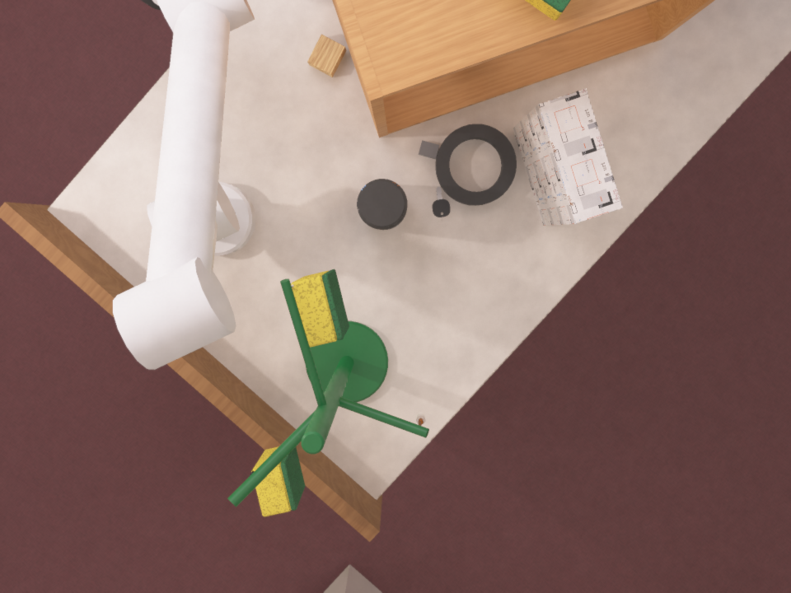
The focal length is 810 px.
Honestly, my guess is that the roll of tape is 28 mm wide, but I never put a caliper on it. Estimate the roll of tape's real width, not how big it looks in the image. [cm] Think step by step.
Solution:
Distance from the camera ≈ 114.5 cm
Edges: (440, 147), (511, 182)
Span in pixels = √((511 - 440)² + (182 - 147)²) = 79 px
Real span = distance from the camera · span in pixels / focal length = 114.5 · 79 / 810 = 11.2 cm
